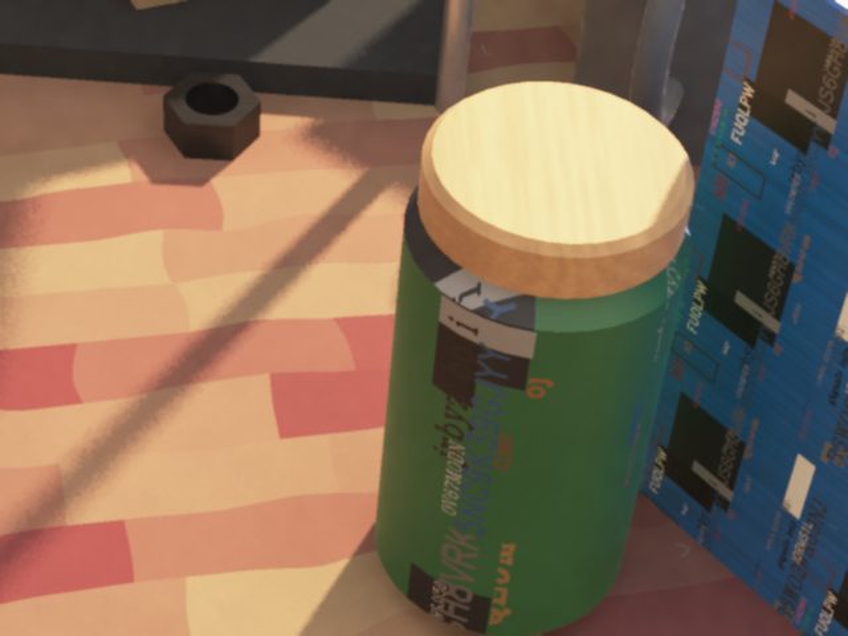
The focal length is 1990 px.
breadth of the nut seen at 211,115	2.9 cm
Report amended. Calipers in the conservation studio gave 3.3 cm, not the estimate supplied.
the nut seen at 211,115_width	3.3 cm
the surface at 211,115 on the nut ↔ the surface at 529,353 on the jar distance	24.6 cm
